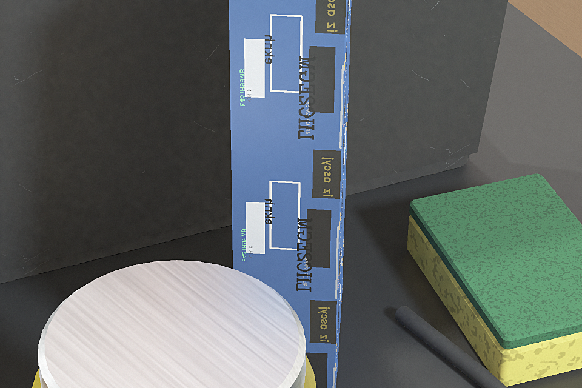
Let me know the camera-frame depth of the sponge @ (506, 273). 69.1 cm
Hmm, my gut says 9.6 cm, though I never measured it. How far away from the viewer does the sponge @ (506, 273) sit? 69.1 cm
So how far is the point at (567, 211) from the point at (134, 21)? 19.6 cm
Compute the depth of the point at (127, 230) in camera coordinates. 73 cm
